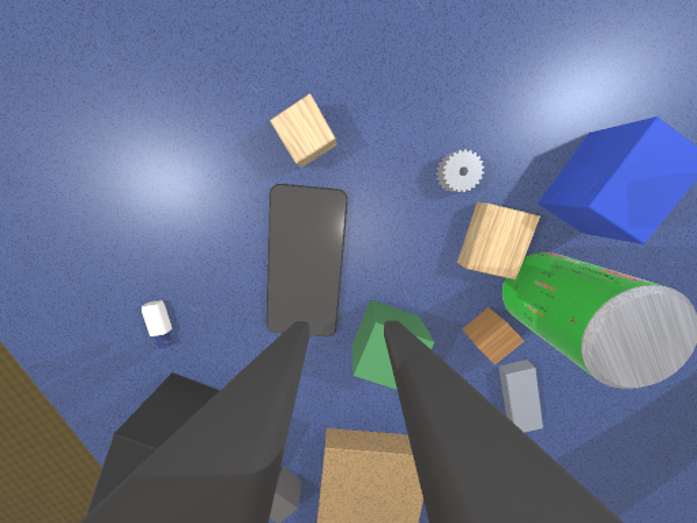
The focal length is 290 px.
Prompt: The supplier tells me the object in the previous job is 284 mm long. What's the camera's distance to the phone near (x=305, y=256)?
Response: 276 mm

